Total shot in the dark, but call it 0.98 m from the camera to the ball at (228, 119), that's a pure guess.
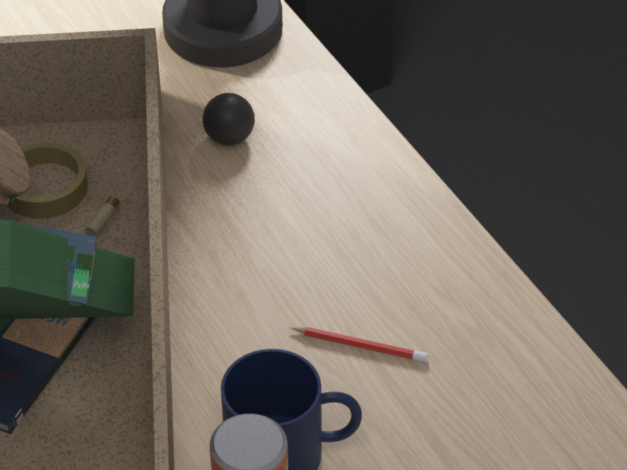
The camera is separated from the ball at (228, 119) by 1.92 m.
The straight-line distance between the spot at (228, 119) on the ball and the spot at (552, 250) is 1.15 m.
